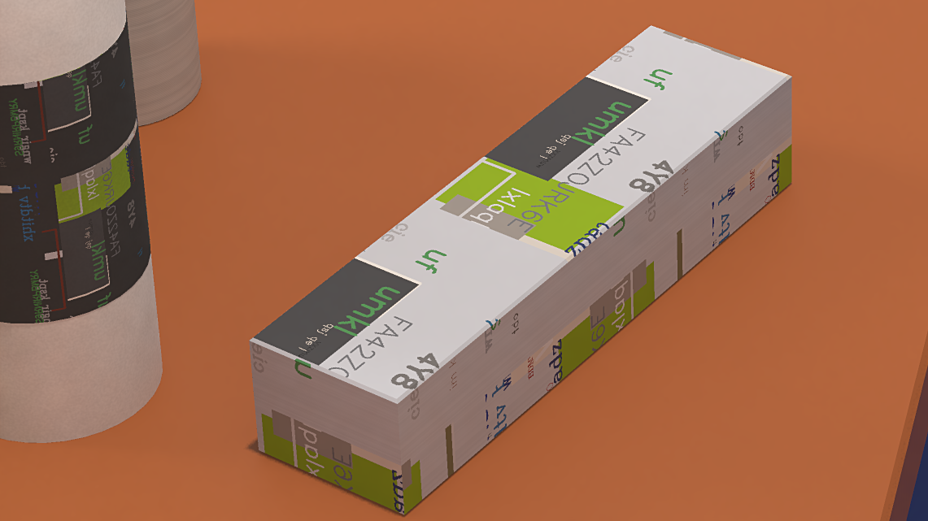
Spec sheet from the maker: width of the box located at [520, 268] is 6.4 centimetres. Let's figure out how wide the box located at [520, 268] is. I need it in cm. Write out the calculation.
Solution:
Real span ~ 6.4 cm (your figure)
Answer: 6.4 cm
